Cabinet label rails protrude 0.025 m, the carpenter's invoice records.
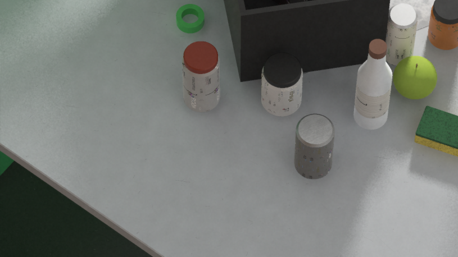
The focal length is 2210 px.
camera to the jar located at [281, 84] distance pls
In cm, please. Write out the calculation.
Real span ≈ 7.0 cm
Opposite edges: (261, 84), (302, 84)
Span in pixels = 302 - 261 = 41 px
Depth = focal length × real span / span in pixels = 2210 × 7.0 / 41 = 377.3 cm
